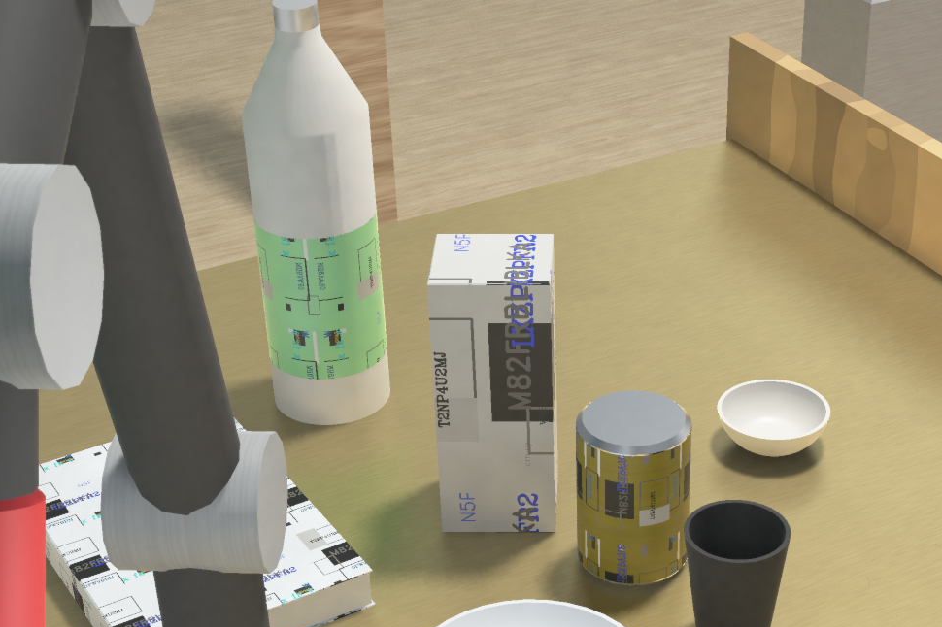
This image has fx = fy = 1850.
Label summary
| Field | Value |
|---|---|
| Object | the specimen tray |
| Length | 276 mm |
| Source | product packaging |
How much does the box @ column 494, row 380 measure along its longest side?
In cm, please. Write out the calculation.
Distance ≈ 123.0 cm
Edge pixels: (490, 234), (495, 531)
Apparent span = √((495 − 490)² + (531 − 234)²) = 297 px
Actual span = distance × apparent span / focal length = 123.0 × 297 / 1850 = 19.7 cm
